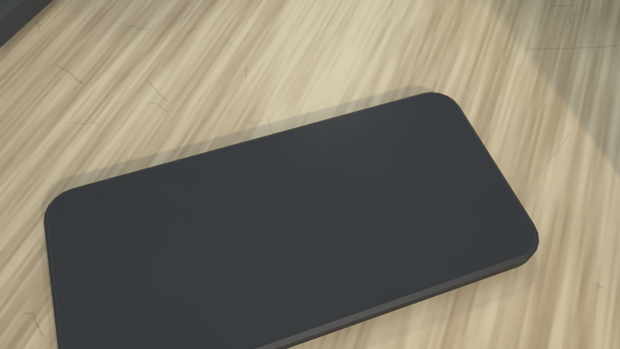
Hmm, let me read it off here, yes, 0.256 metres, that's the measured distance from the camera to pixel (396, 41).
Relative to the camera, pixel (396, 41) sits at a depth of 0.256 metres.
